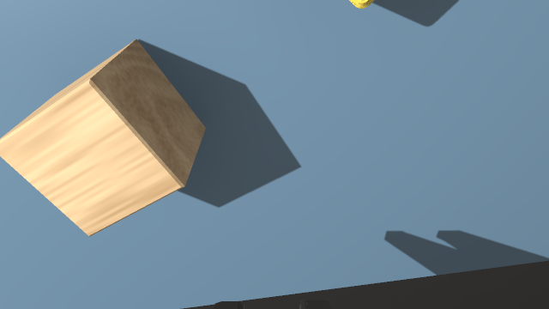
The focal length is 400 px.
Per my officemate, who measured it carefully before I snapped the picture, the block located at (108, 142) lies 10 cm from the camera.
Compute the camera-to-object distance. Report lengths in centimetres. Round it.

Using the given value, 10 cm.

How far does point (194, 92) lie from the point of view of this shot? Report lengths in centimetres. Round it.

13 cm.

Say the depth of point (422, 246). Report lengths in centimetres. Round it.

The depth is 16 cm.

